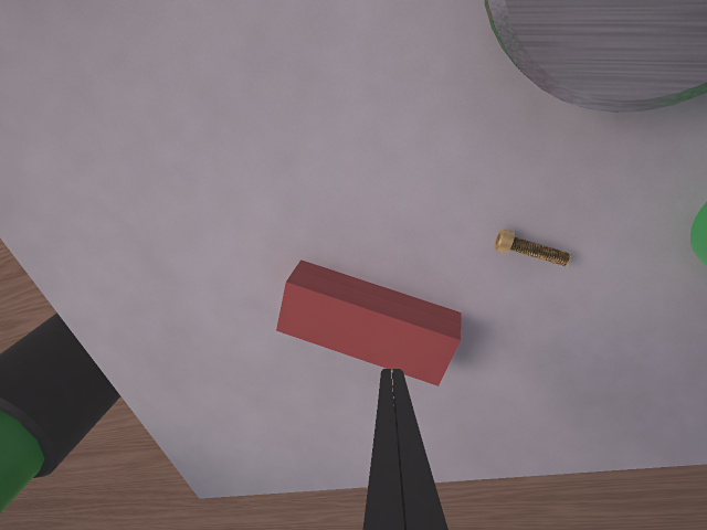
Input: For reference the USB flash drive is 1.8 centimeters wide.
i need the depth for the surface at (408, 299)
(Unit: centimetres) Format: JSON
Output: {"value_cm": 21.1}
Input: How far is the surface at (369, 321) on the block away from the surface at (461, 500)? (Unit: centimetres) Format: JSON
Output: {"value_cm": 127.4}
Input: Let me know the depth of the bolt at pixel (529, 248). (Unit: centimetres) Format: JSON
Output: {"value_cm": 18.4}
